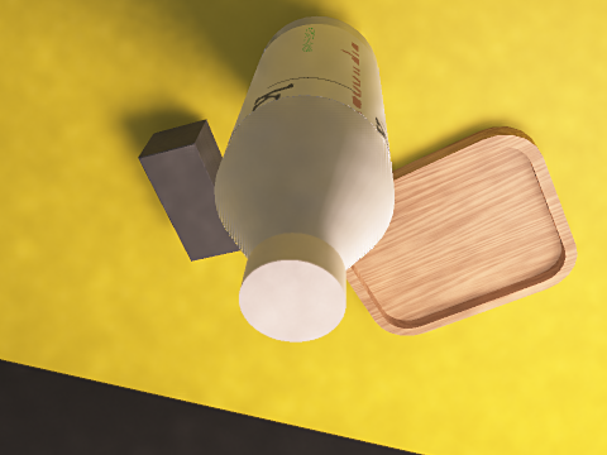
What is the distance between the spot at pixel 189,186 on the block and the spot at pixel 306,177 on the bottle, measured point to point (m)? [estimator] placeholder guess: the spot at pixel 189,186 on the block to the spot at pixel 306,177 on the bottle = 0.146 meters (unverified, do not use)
0.153

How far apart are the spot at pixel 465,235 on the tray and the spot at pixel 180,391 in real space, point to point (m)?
0.255

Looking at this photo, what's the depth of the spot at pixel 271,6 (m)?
0.296

